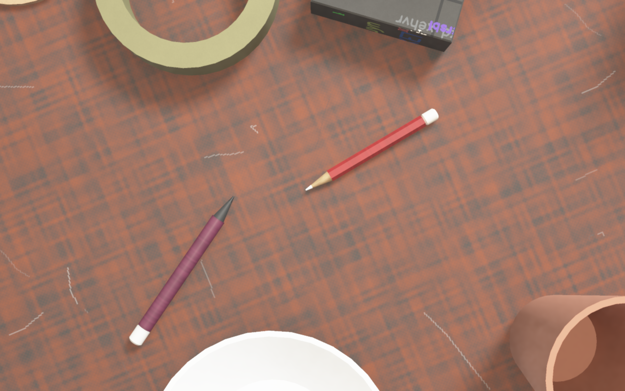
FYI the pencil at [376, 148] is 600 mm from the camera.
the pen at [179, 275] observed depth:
596 mm
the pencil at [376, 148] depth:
600 mm
